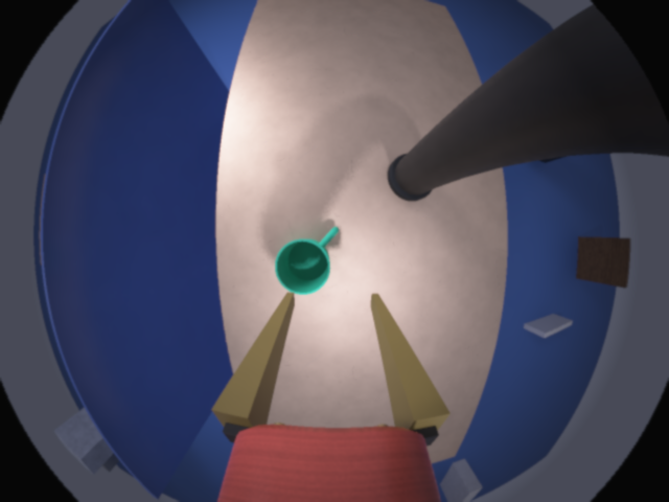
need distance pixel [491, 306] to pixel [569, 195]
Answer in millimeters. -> 2144 millimetres
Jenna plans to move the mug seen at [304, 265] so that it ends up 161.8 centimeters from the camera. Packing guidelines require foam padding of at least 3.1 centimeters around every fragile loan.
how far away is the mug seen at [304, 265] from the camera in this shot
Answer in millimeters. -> 387 millimetres
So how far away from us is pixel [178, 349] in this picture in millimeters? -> 588 millimetres
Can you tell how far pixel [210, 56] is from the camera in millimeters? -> 1054 millimetres
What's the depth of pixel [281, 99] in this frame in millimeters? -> 370 millimetres
